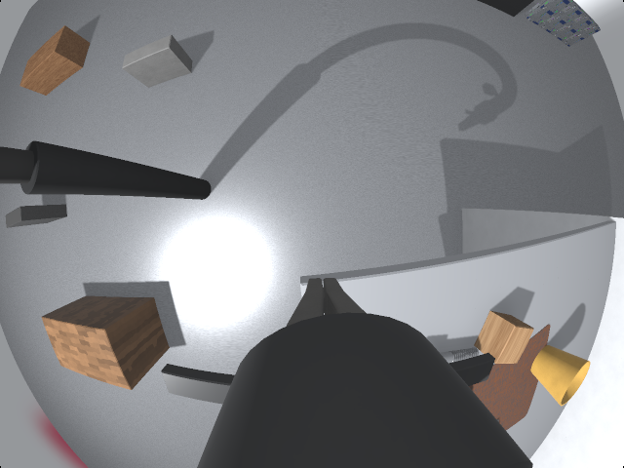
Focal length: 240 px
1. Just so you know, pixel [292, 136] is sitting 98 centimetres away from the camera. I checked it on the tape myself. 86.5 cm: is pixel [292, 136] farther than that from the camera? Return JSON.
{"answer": true}
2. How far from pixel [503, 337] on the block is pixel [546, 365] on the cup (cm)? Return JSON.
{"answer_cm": 20.8}
